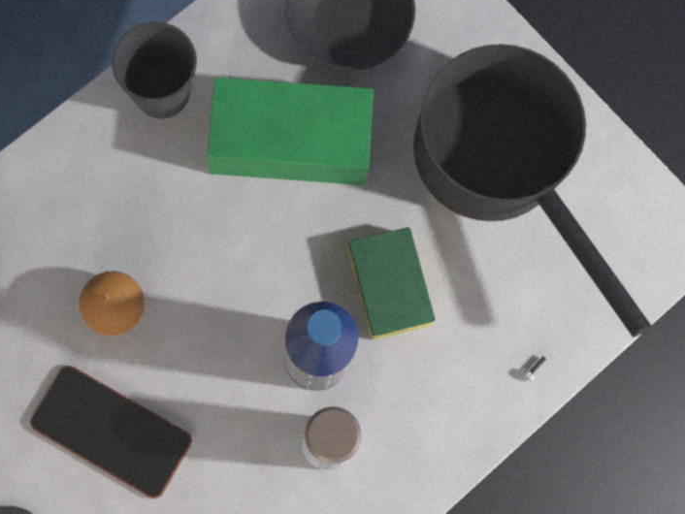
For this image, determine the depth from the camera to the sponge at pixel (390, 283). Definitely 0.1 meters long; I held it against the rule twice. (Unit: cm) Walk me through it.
Actual span = 10.0 cm (given)
Edges: (378, 234), (403, 331)
Span in pixels = √((403 - 378)² + (331 - 234)²) = 100 px
Focal length ≈ 1270 px
Depth = focal length · actual span / span in pixels = 1270 · 10.0 / 100 = 127.0 cm
